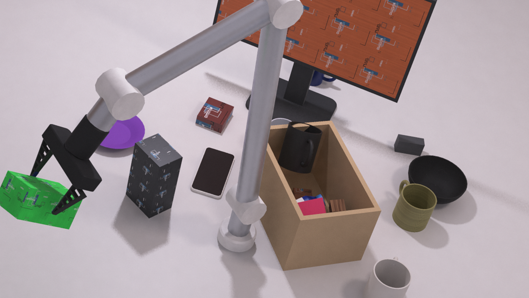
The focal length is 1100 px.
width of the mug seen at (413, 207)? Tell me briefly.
The true width of the mug seen at (413, 207) is 0.09 m.
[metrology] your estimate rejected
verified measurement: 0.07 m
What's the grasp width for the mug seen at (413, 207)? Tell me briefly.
The true width of the mug seen at (413, 207) is 0.07 m.
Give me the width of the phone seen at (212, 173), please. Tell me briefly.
The phone seen at (212, 173) measures 0.06 m across.
